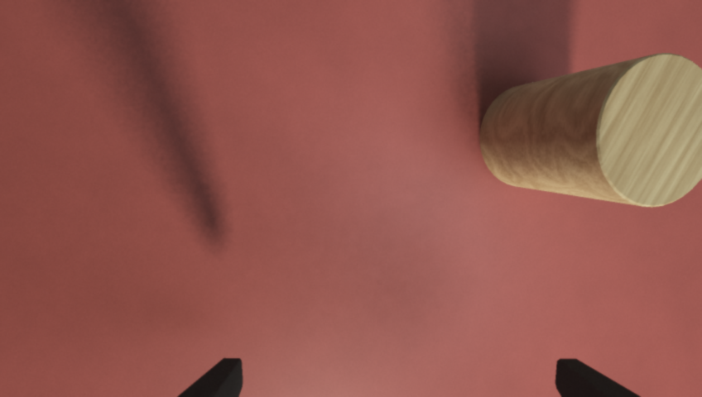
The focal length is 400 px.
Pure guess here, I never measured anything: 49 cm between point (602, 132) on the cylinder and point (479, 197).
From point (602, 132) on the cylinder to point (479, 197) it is 6.6 cm.
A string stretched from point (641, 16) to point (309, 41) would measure 14.8 cm.
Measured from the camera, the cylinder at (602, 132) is 10.8 cm away.
